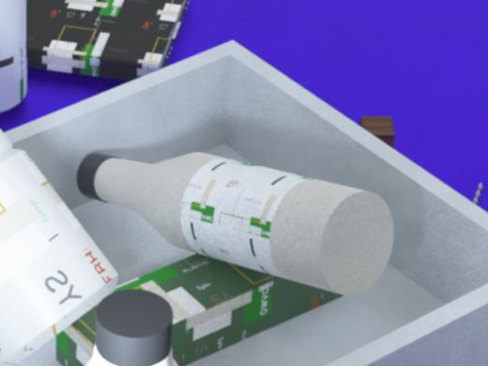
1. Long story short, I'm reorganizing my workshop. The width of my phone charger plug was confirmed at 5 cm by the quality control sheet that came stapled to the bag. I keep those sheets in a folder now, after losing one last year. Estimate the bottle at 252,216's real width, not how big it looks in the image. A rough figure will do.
~6 cm
